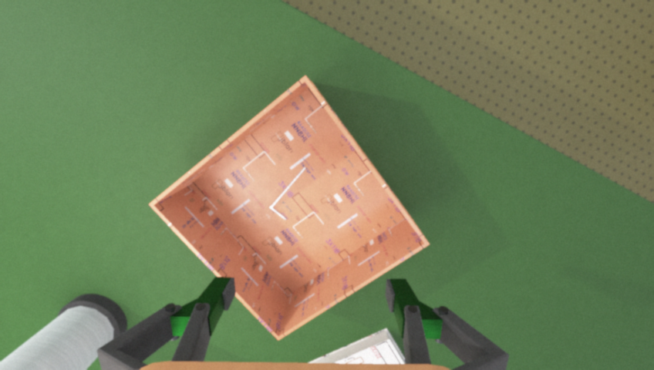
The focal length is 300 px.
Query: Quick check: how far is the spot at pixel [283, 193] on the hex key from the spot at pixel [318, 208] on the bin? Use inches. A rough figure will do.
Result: Straight-line distance, the spot at pixel [283, 193] on the hex key to the spot at pixel [318, 208] on the bin: 2 in.
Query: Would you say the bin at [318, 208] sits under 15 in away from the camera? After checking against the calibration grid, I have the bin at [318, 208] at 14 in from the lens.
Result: yes
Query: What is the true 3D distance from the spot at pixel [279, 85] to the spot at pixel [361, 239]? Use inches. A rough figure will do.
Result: The Euclidean distance from the spot at pixel [279, 85] to the spot at pixel [361, 239] measures 8 in.
